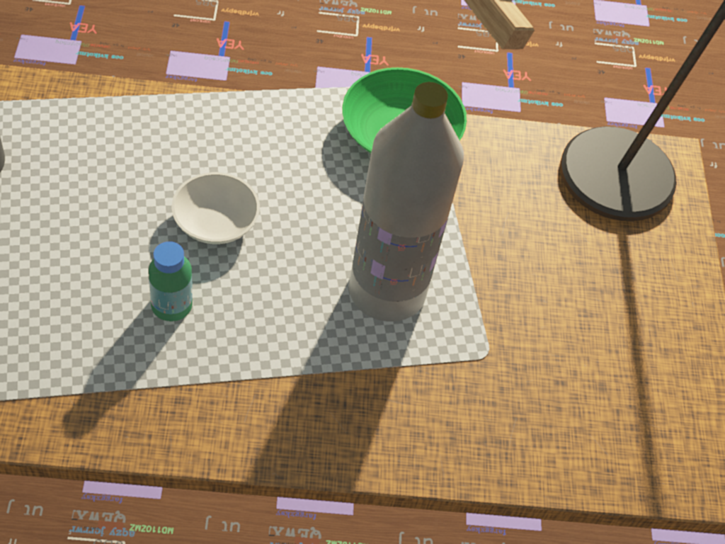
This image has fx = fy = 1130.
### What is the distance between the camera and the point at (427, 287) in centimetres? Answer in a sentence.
The point at (427, 287) sits about 121.5 centimetres away.

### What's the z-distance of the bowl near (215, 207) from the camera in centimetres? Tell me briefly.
Estimated at 129.1 centimetres.

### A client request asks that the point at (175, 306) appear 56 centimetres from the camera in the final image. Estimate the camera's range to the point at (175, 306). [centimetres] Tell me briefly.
About 118.1 centimetres.

